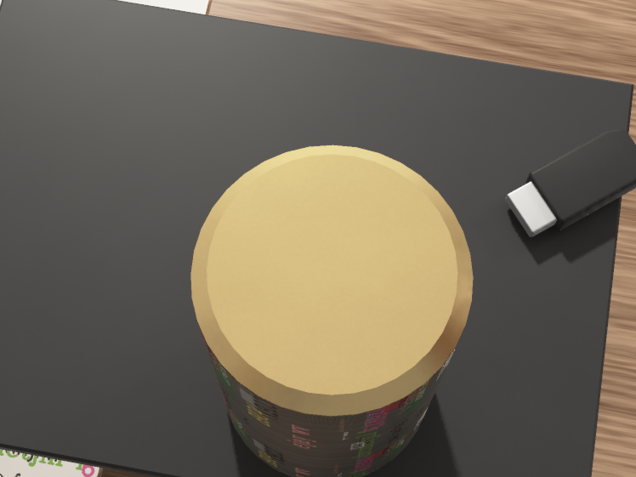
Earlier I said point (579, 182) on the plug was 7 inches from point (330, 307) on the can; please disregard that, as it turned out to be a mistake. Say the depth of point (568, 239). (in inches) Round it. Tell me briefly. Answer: Maybe 17 inches.
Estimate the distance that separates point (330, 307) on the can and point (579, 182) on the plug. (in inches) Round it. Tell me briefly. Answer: Roughly 6 inches in a straight line.
